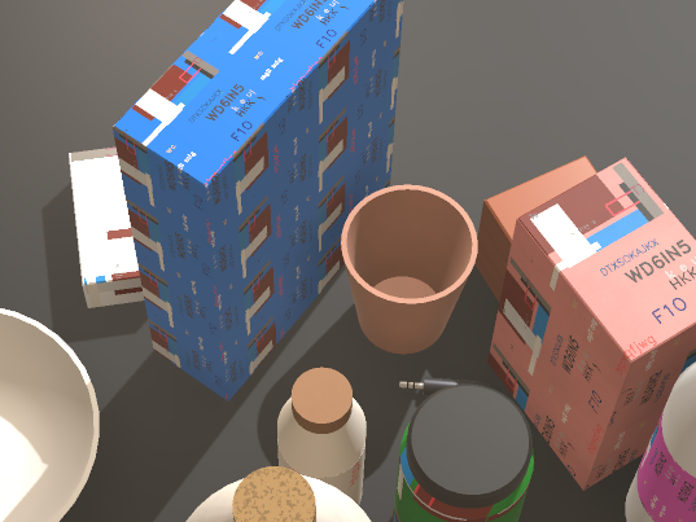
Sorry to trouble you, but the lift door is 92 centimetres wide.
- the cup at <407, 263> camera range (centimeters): 101
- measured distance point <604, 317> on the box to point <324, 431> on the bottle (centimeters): 15
